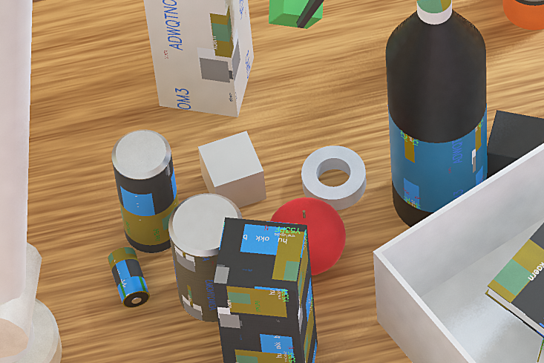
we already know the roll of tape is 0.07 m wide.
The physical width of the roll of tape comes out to 0.07 m.
